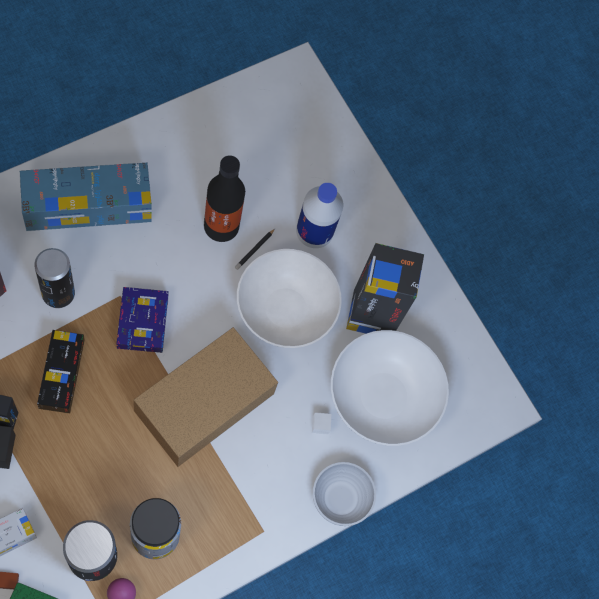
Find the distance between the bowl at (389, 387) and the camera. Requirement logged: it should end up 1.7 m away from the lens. 1.9 m.
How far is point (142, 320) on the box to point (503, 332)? 1.3 m.
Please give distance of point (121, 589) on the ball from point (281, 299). 0.5 m.
